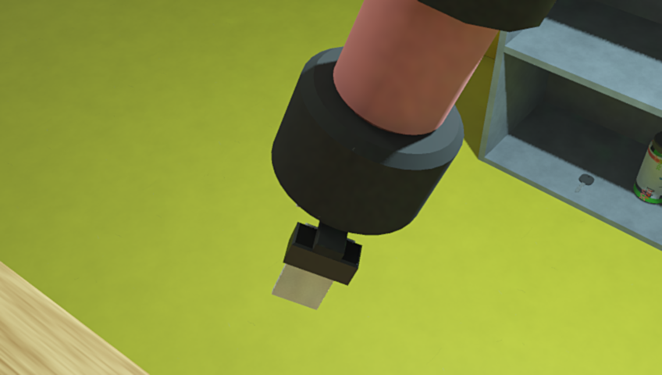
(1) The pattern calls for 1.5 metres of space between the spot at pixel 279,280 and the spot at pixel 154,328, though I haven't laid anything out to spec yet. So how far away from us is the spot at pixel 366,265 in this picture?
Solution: Around 1.334 metres
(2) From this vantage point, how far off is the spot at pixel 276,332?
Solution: Around 1.233 metres
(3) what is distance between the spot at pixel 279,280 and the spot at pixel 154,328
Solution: Around 0.956 metres
